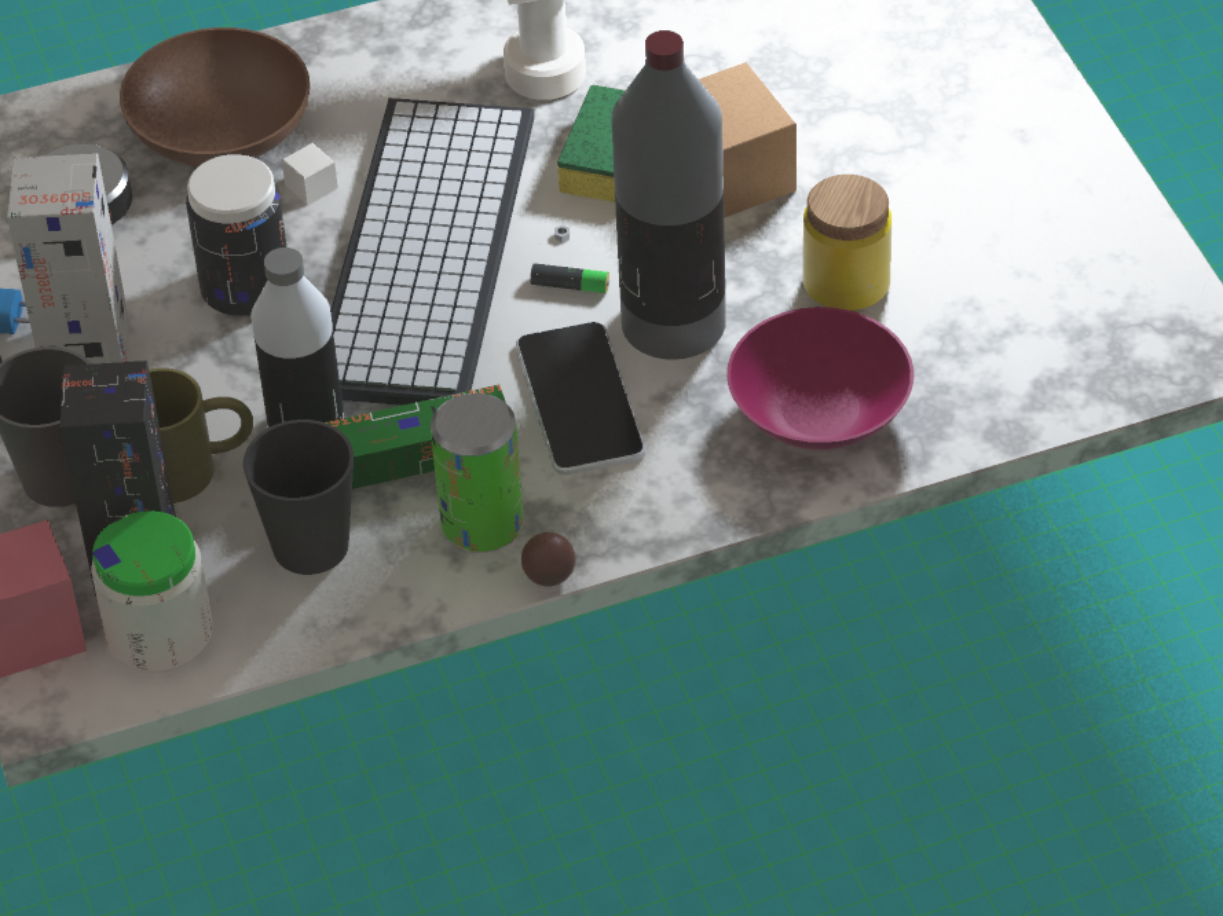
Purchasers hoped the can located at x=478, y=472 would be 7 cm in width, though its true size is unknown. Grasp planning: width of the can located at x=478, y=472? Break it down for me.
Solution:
Distance ~ 289.2 cm
Edges: (437, 476), (519, 469)
Size in the image = sqrt((519 - 437)**2 + (476 - 469)**2) = 82 px
Focal length ~ 3720 px
True size = distance * size in the image / focal length = 289.2 * 82 / 3720 = 6.4 cm
